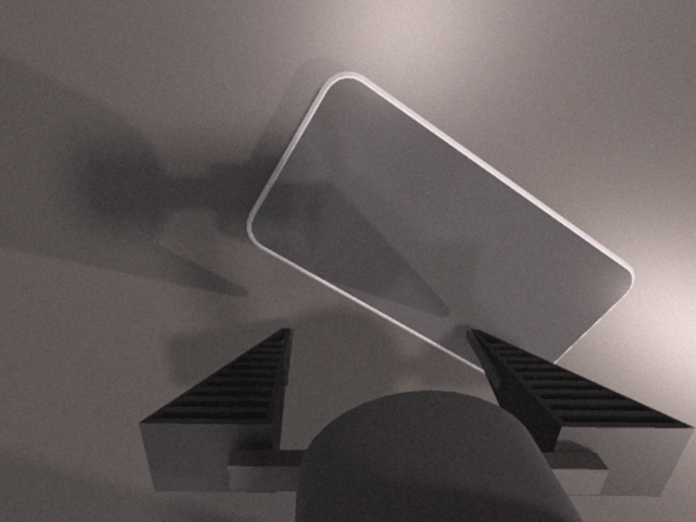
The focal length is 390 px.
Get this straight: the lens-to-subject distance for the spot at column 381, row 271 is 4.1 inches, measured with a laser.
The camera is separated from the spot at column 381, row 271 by 4.1 inches.
